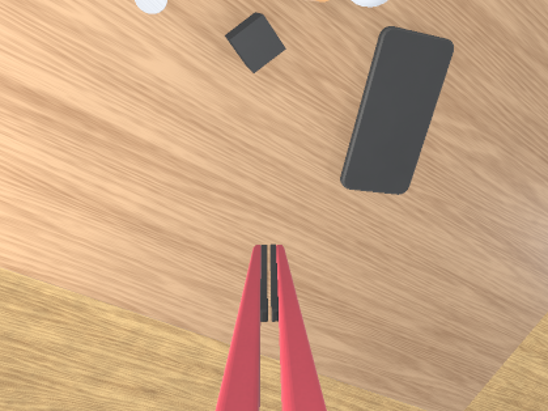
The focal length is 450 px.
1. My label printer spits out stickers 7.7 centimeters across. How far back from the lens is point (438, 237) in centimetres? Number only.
47.1
